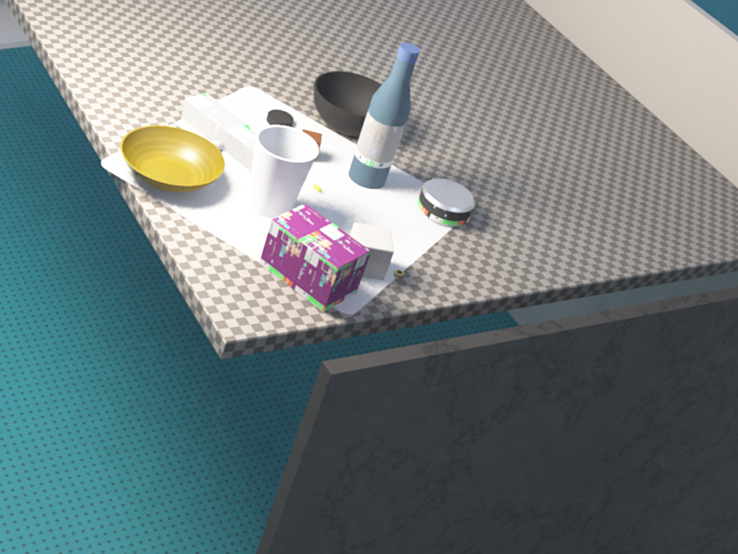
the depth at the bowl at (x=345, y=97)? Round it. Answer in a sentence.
The camera is 2m from the bowl at (x=345, y=97).
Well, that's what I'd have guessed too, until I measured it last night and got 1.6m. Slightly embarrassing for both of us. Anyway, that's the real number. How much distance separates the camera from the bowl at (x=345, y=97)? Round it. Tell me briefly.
Based on your figure, 1.6m.
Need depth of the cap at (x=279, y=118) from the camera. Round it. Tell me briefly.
1.5m.
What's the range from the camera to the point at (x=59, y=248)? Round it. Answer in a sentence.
The camera is 2m from the point at (x=59, y=248).
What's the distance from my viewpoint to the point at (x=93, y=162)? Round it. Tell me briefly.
Depth: 2.2m.
